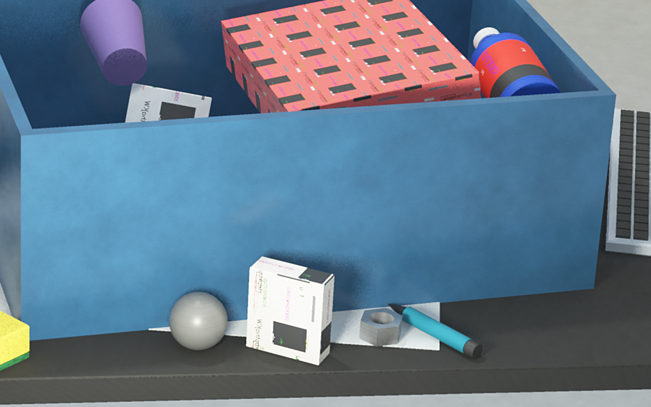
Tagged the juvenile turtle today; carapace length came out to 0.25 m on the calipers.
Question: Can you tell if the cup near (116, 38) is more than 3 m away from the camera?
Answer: No

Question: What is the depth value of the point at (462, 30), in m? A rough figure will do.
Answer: 2.8 m

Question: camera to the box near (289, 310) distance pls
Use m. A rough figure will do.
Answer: 2.4 m

